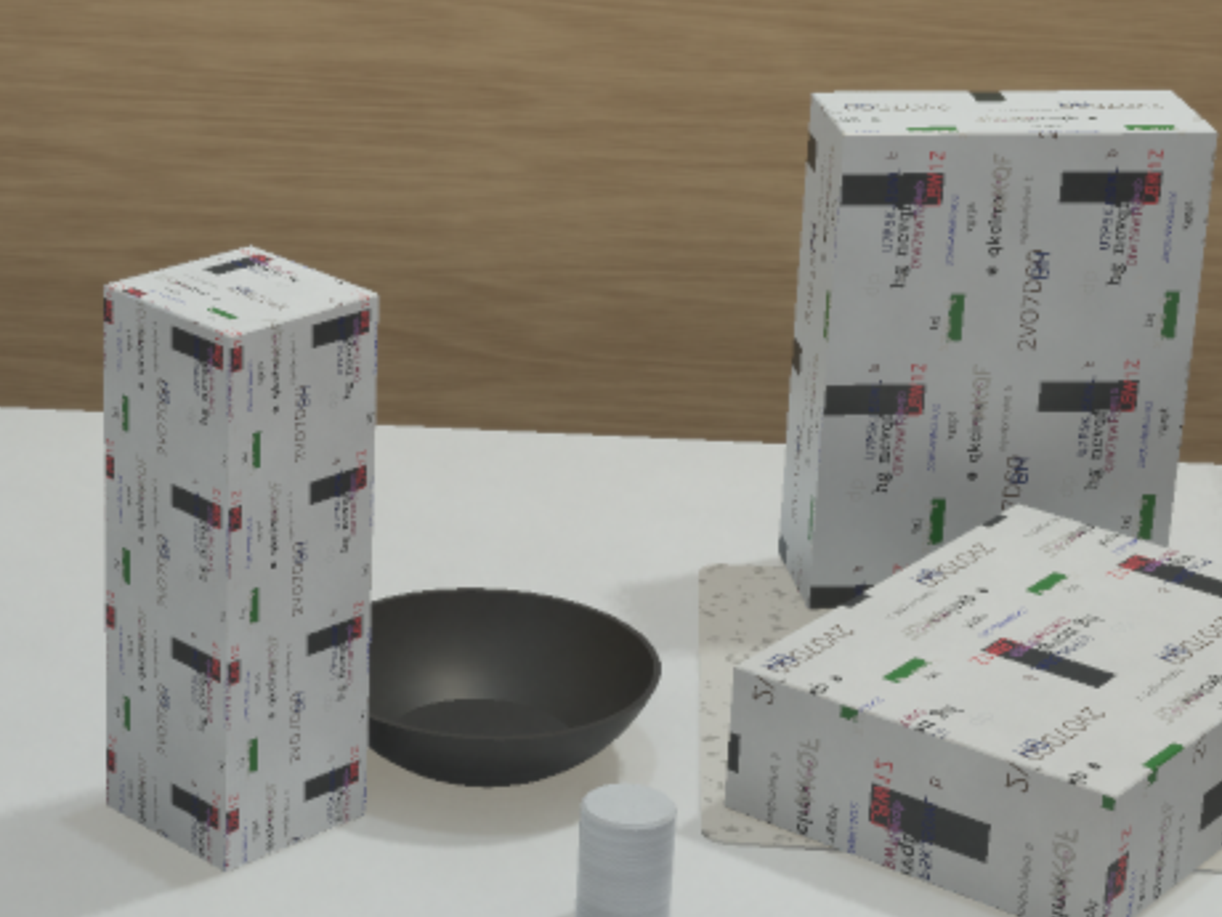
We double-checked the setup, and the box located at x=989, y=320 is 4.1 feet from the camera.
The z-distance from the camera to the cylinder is 3.4 feet.
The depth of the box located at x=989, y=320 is 4.1 feet.
